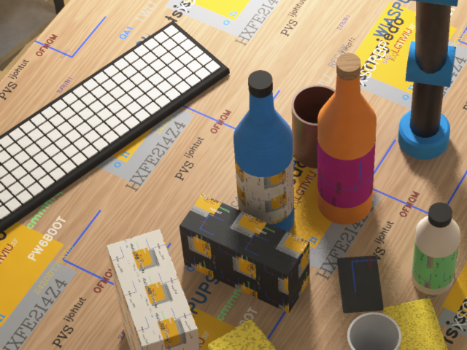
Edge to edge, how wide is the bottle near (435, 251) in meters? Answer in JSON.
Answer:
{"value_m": 0.06}
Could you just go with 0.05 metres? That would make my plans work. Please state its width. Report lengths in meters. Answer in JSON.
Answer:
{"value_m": 0.06}
